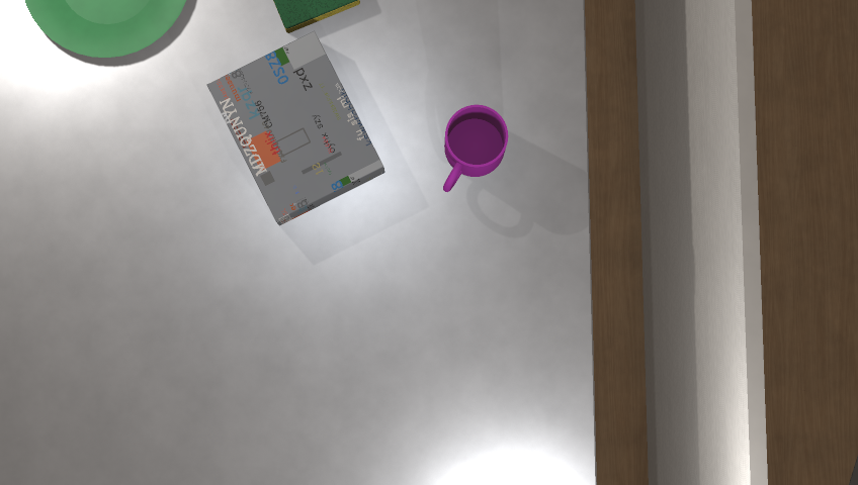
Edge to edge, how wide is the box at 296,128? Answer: I'd estimate 0.15 m.
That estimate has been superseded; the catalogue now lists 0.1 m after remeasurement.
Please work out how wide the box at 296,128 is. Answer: Based on your figure, 0.1 m.
